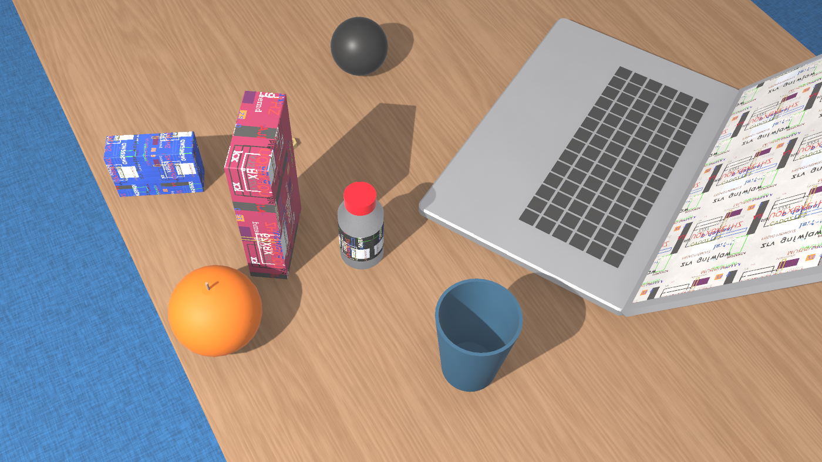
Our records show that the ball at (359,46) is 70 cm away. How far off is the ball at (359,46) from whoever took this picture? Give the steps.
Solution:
Depth = 70.0 cm (from the question)
No estimate is needed, so the answer is 70.0 cm.
